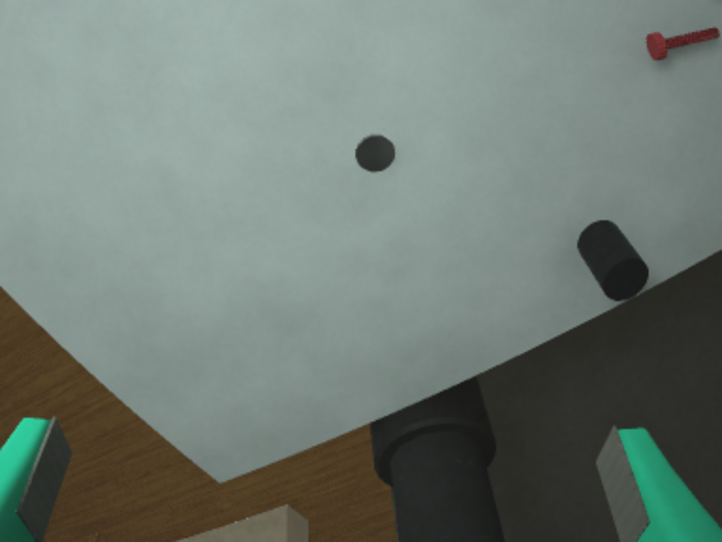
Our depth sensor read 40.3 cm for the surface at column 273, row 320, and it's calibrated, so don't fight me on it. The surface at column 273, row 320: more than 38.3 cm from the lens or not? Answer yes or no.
Yes.

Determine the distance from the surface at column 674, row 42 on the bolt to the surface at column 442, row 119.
Roughly 14.2 cm.

